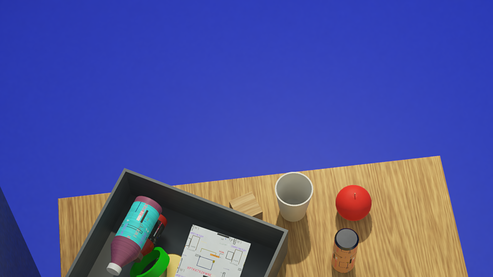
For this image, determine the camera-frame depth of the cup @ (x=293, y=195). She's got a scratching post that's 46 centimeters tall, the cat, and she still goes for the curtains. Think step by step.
Real span ≈ 11.8 cm
Edge pixels: (294, 172), (294, 221)
Span in the image = 221 - 172 = 49 px
Focal length ≈ 1110 px
Distance = focal length · real span / span in the image = 1110 · 11.8 / 49 = 267.3 cm
